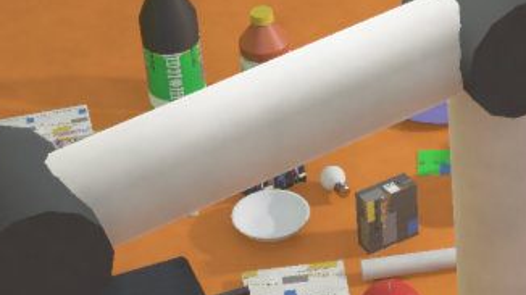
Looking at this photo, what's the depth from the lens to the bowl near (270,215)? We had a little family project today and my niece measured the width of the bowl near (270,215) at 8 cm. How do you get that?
Real size = 8.0 cm, as given
Edges: (233, 216), (308, 216)
Apparent size = 308 - 233 = 75 px
Focal length ≈ 1830 px
Distance from the camera = focal length · real size / apparent size = 1830 · 8.0 / 75 = 195.2 cm
